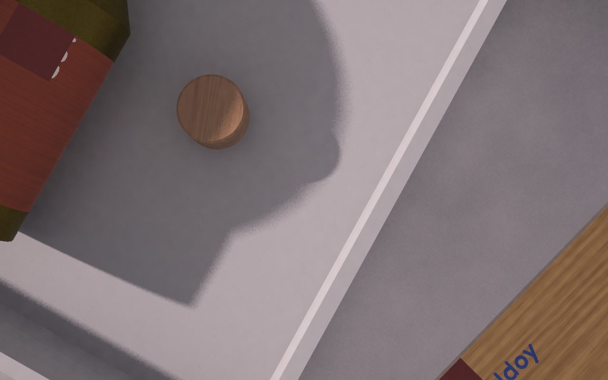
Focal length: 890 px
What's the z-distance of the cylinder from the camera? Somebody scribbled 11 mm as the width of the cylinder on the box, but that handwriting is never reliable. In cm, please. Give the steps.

True span ≈ 3.1 cm
Edges: (181, 128), (243, 96)
Span in the image = √((243 - 181)² + (128 - 96)²) = 70 px
Distance = focal length × true span / span in the image = 890 × 3.1 / 70 = 39.4 cm
